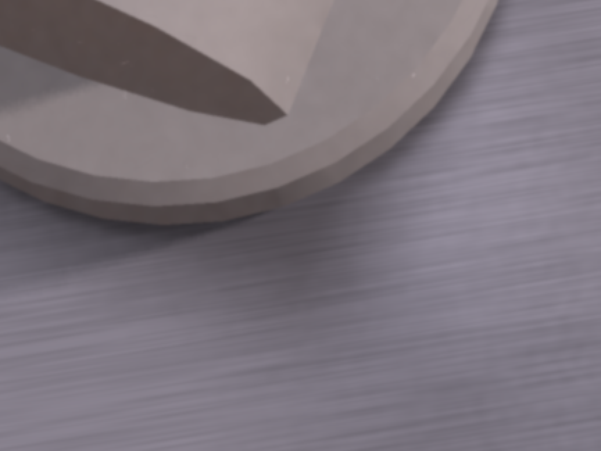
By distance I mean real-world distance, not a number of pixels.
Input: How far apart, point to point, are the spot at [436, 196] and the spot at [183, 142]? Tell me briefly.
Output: My estimate is 59 mm.
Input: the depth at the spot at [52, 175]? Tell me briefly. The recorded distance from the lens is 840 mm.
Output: It's 840 mm away.
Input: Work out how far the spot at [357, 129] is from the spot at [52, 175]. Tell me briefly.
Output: It comes to 57 mm.
